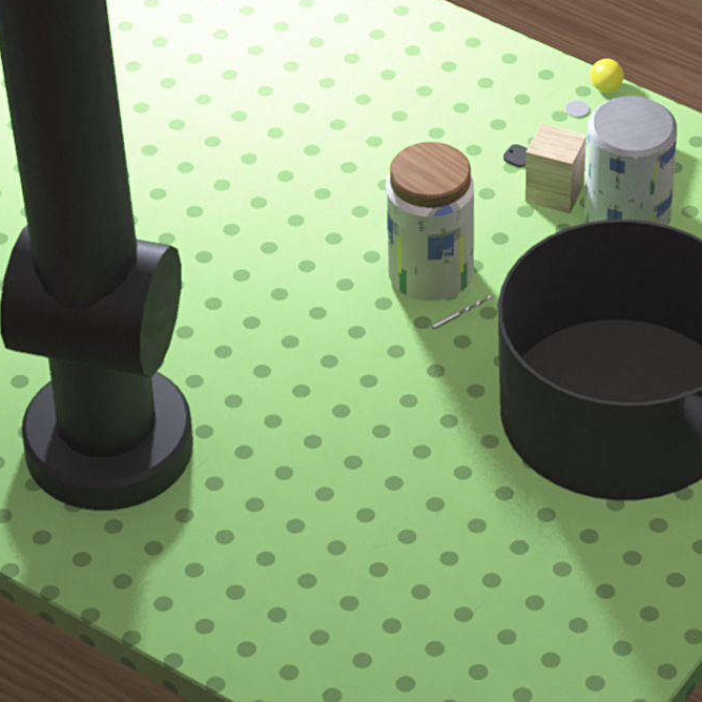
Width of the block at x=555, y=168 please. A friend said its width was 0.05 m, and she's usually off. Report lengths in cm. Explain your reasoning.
Distance: about 266.7 cm
Opposite edges: (525, 160), (584, 175)
Span in pixels = sqrt((584 - 525)^2 + (175 - 160)^2) = 61 px
Focal length: about 3150 px
Real span = distance * span in pixels / focal length = 266.7 * 61 / 3150 = 5.2 cm
